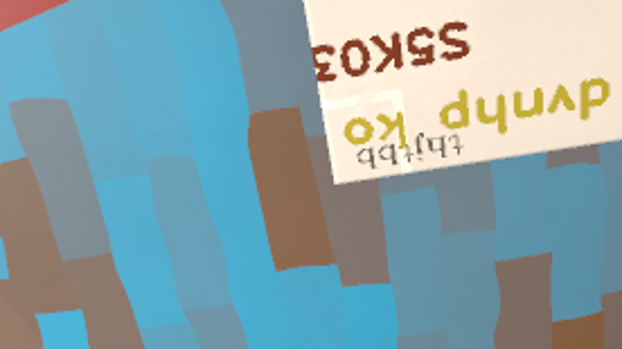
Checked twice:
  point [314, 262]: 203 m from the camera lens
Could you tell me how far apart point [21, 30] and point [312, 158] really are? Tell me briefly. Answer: Roughly 67mm in a straight line.
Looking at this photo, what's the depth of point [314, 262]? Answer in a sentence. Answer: About 203mm, going by the photo. Is 203 m a typo?
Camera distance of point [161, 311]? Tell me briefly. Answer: 209mm from the camera.
